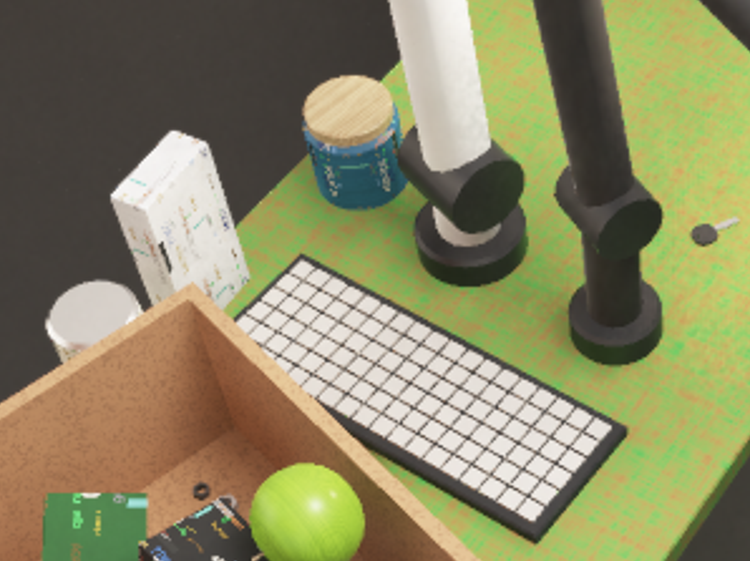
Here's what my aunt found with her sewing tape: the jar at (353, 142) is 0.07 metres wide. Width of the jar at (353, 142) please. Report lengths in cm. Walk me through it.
Real span: about 7.0 cm (given)
No estimate is needed, so the answer is 7.0 cm.
